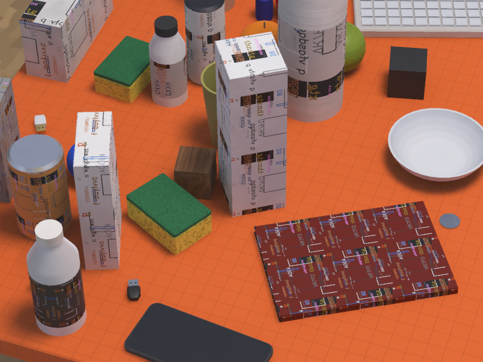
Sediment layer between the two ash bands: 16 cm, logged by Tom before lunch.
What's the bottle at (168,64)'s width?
5 cm
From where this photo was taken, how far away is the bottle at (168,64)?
192 cm
